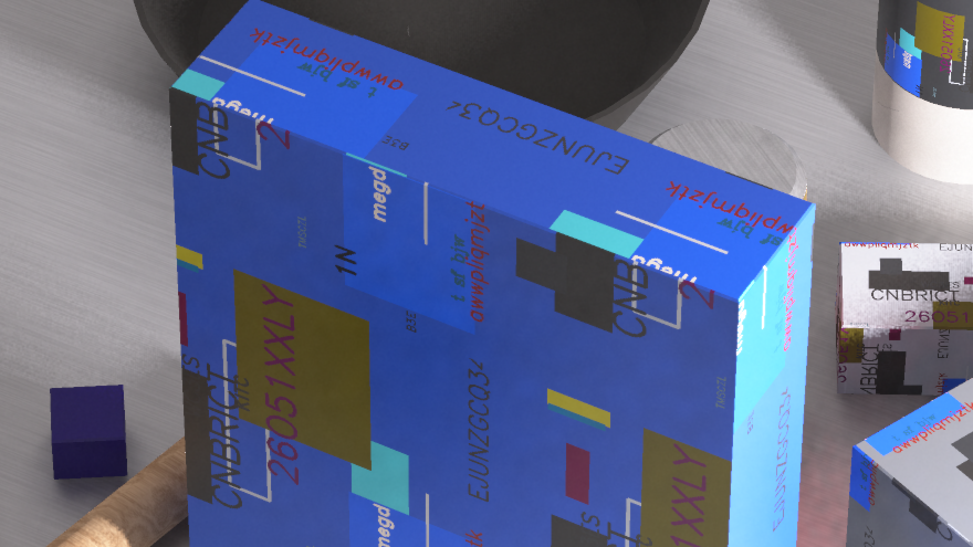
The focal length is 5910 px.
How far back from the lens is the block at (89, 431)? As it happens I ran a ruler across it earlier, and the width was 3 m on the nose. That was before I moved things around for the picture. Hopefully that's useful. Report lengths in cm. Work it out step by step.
3 m can't be right, so I'll go by the picture.
Physical size ≈ 2.8 cm
Endpoints: (51, 433), (125, 430)
Apparent size = √((125 − 51)² + (433 − 430)²) = 74 px
Distance from the camera = focal length × physical size / apparent size = 5910 × 2.8 / 74 = 223.6 cm
